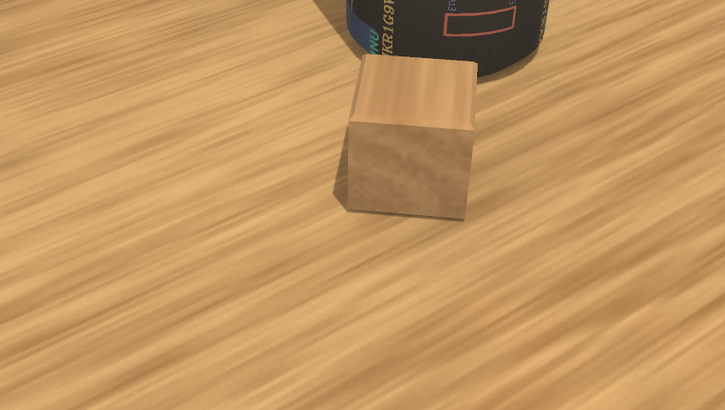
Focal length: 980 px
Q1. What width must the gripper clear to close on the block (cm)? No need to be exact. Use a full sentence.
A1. Measured across, the block comes to 3 cm.

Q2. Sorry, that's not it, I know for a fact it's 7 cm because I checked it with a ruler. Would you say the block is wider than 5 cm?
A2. yes

